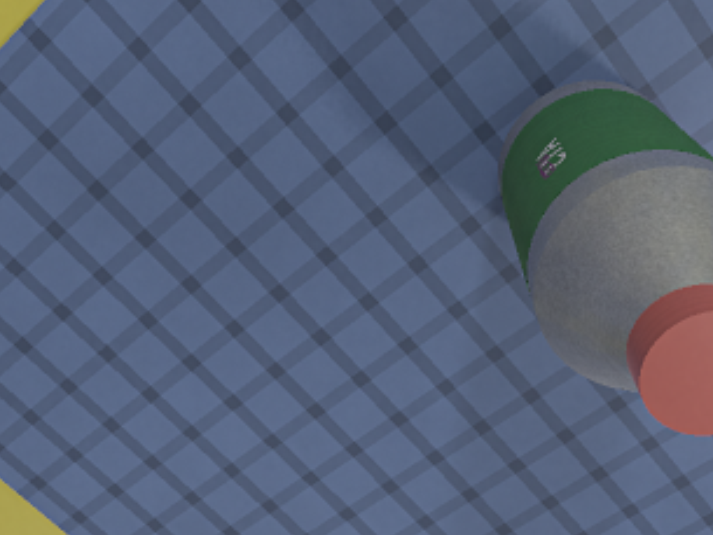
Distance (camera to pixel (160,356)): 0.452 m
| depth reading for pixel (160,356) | 0.452 m |
